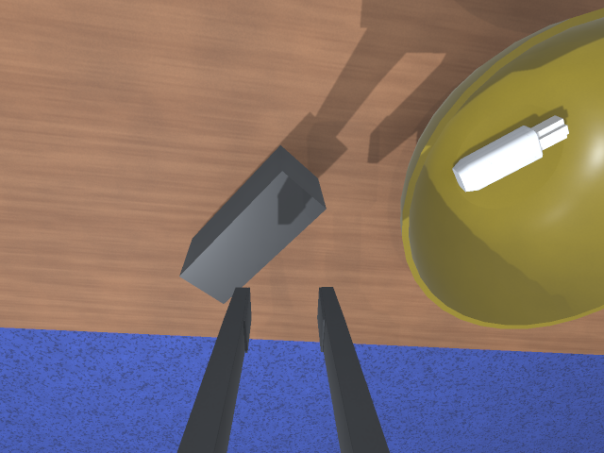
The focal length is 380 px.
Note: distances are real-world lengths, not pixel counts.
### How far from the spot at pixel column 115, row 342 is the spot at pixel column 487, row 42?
From the spot at pixel column 487, row 42 to the spot at pixel column 115, row 342 it is 153 centimeters.

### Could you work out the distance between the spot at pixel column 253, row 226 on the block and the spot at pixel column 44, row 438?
The 3D distance between the spot at pixel column 253, row 226 on the block and the spot at pixel column 44, row 438 comes to 204.2 centimeters.

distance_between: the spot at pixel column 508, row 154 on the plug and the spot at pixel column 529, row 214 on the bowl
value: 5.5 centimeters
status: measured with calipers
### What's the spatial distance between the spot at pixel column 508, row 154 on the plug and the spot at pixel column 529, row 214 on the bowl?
Between the spot at pixel column 508, row 154 on the plug and the spot at pixel column 529, row 214 on the bowl, the distance is 5.5 centimeters.

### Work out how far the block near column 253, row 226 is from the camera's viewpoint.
Seen from the camera, the block near column 253, row 226 lies at a depth of 18.6 centimeters.

